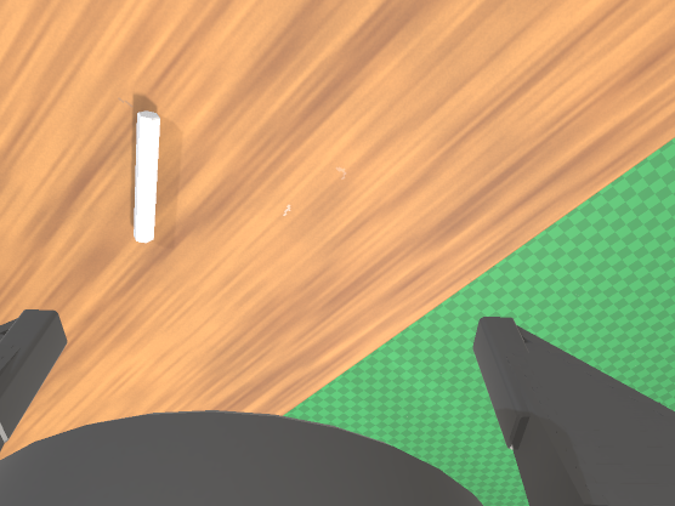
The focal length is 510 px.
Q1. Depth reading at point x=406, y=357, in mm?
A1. Roughly 1240 mm

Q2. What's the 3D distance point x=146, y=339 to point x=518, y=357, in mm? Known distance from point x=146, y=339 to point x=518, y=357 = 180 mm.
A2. 180 mm

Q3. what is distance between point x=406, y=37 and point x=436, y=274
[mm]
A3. Roughly 95 mm

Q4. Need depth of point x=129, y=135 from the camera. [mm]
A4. Roughly 178 mm

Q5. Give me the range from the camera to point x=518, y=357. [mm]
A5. Roughly 99 mm

